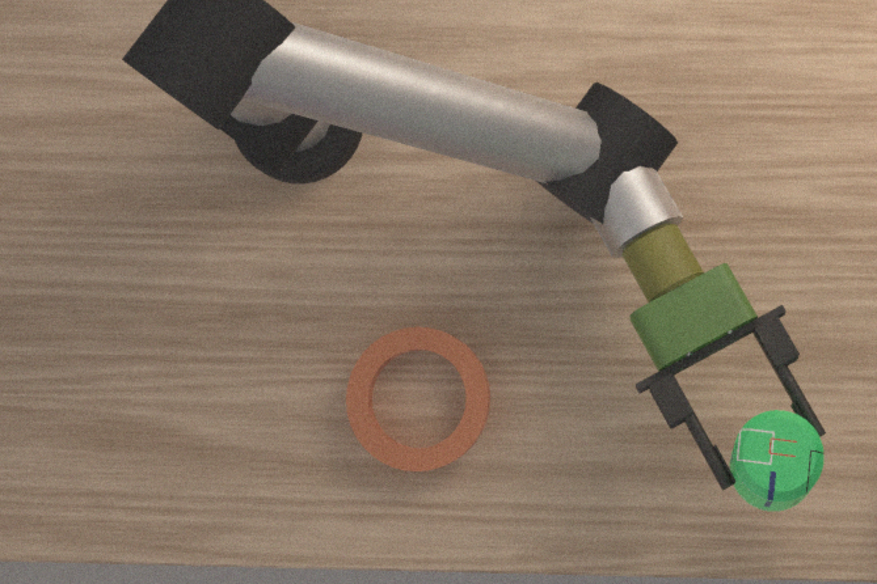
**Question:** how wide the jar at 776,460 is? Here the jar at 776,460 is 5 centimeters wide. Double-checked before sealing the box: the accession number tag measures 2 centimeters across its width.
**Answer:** 5 centimeters

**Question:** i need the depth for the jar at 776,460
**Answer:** 106 centimeters

